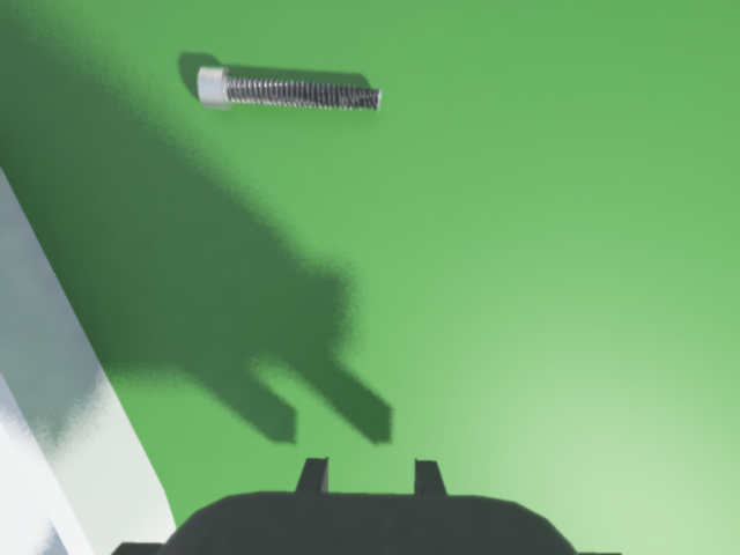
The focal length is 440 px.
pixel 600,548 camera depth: 15 cm.
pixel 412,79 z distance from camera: 14.3 cm.
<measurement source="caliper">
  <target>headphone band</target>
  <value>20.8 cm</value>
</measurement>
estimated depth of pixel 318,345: 14.6 cm.
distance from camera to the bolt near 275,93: 13.4 cm.
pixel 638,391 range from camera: 14.8 cm.
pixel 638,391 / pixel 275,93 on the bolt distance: 15.2 cm.
